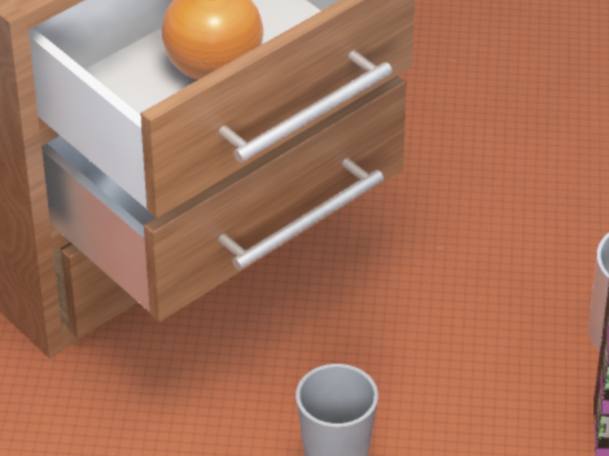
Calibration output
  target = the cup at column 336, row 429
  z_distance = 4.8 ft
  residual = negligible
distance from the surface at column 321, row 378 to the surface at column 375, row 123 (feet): 0.6
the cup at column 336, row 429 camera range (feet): 4.8
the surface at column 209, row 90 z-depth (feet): 4.5
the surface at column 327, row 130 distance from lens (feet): 4.9
